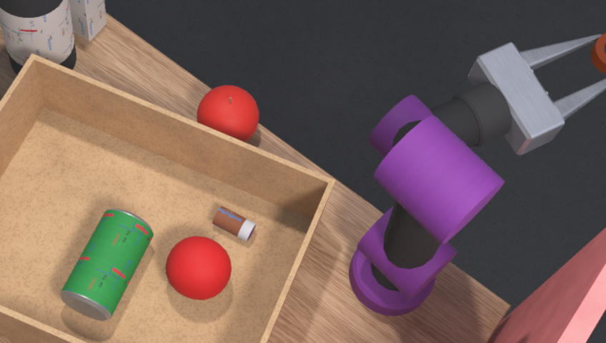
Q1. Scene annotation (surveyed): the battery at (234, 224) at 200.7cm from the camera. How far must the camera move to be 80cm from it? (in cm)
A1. 120.7cm

